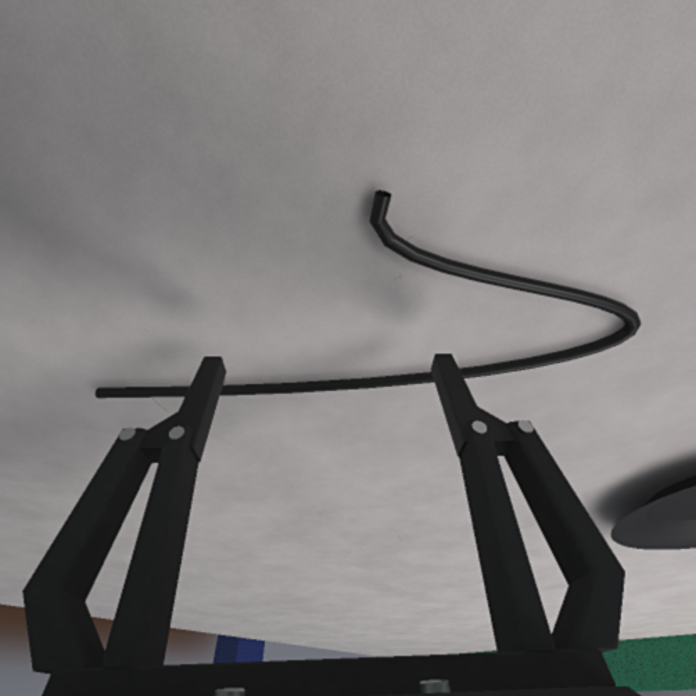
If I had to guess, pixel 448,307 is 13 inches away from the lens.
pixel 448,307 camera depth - 6 inches.
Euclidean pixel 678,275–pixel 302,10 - 7 inches.
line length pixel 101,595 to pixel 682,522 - 29 inches.
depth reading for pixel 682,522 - 13 inches.
